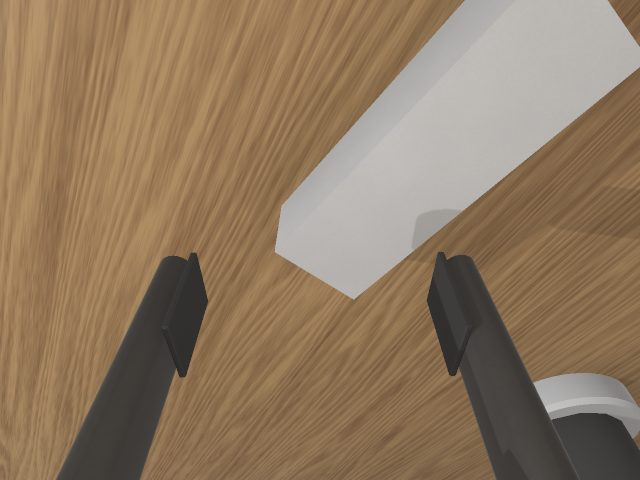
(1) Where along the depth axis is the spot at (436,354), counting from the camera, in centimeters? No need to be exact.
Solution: 25
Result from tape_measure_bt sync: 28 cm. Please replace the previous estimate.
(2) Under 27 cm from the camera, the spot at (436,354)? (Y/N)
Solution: N
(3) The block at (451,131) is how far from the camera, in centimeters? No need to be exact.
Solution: 14
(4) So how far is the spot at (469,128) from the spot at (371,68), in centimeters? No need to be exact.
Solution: 5
